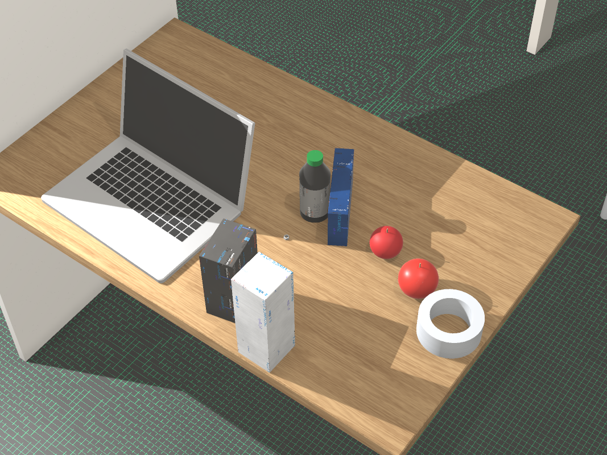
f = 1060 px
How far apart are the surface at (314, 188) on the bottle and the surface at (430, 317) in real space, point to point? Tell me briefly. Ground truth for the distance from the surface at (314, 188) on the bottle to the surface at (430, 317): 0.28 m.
0.28 m, as you mentioned.
